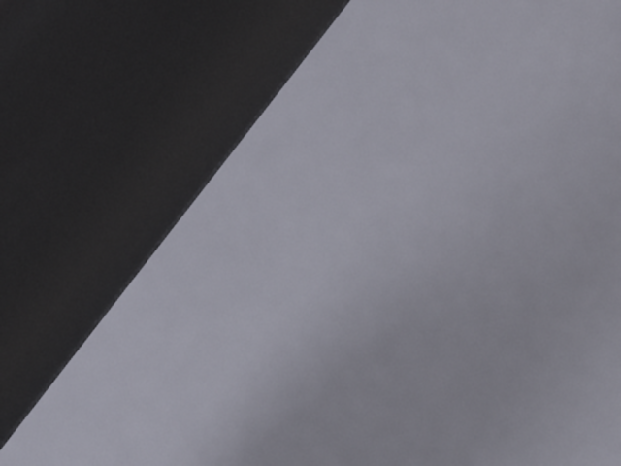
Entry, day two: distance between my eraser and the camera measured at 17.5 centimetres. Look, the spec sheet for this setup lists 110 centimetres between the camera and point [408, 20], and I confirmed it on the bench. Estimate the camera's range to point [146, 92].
about 47.9 centimetres
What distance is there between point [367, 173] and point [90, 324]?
about 59.7 centimetres
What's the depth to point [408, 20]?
110 centimetres
